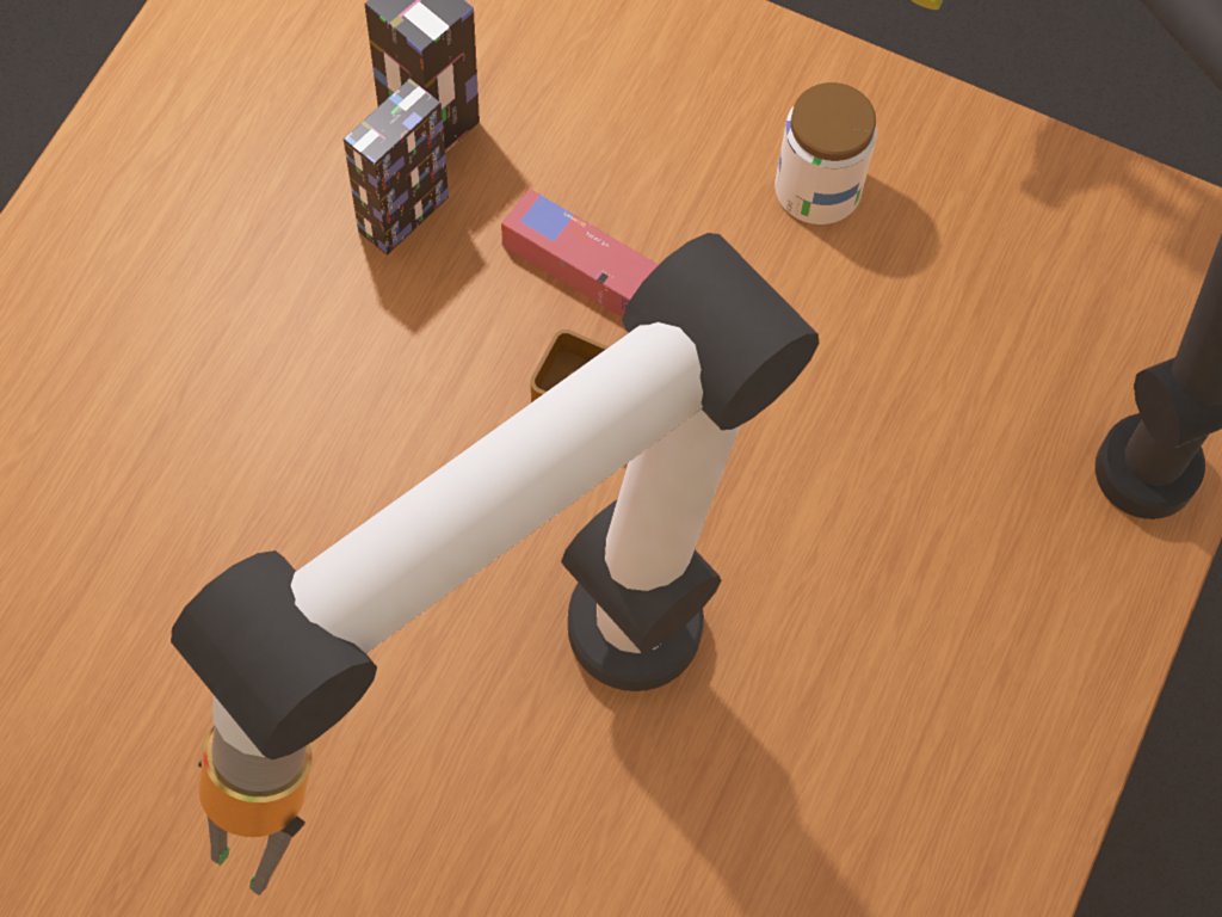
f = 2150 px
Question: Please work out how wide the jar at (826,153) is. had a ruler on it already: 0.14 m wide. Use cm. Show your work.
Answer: Actual size = 14.0 cm, as given
No estimate is needed, so the answer is 14.0 cm.
